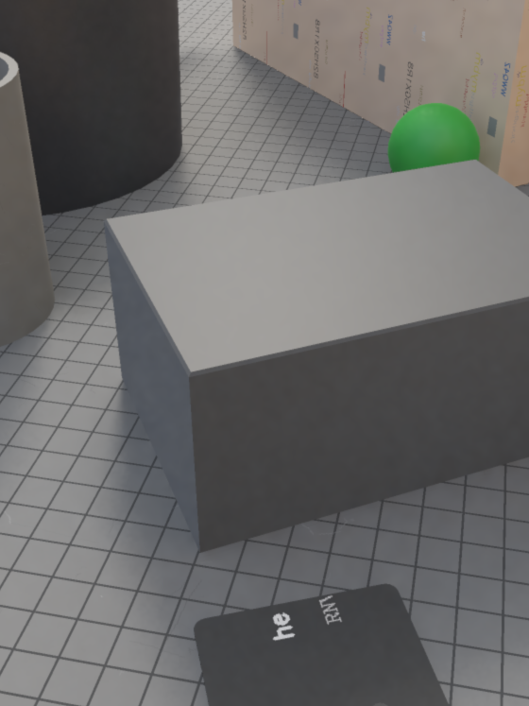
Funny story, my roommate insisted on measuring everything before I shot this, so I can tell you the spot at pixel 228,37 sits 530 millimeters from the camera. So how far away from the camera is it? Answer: Based on your figure, 530 millimeters.
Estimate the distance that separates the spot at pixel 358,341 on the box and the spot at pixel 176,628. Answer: It comes to 70 millimeters.
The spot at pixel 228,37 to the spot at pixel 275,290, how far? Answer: Straight line: 370 millimeters.
